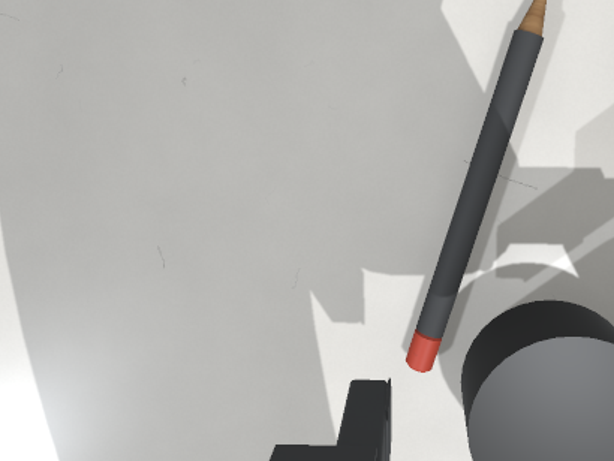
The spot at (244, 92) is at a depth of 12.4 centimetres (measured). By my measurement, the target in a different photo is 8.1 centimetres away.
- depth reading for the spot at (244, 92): 12.4 centimetres.
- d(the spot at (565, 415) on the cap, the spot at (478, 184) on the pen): 4.8 centimetres.
